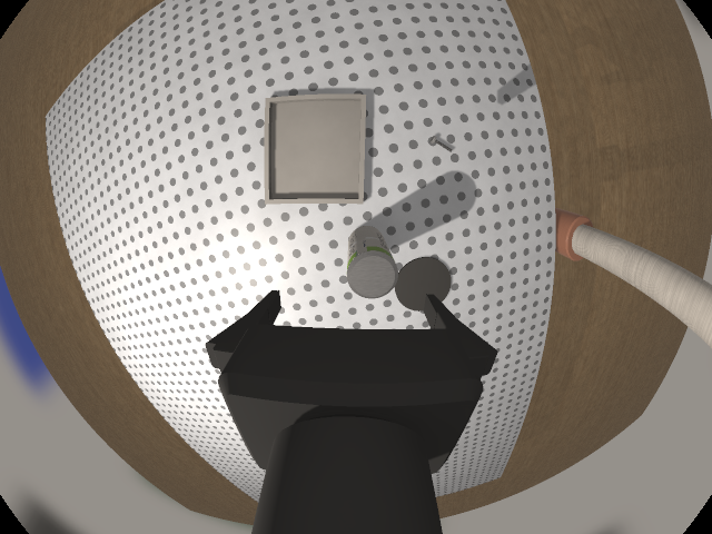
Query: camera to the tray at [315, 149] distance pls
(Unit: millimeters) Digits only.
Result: 338
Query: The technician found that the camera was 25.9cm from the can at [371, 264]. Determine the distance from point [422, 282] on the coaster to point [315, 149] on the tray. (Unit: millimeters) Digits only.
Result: 257
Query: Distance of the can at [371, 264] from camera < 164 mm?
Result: nope
